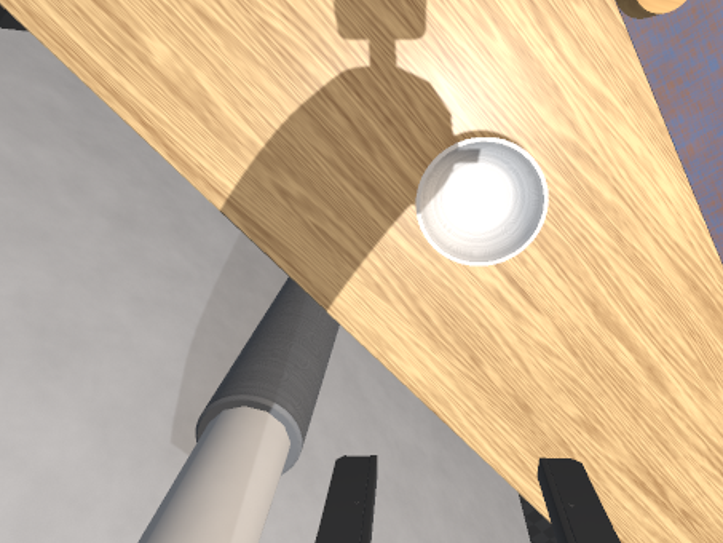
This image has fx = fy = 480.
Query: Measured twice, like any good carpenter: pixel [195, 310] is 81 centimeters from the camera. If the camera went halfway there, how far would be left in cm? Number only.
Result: 40.5
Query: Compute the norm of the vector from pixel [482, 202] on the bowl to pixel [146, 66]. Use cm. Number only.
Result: 33.9
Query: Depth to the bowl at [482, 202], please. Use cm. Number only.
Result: 46.4
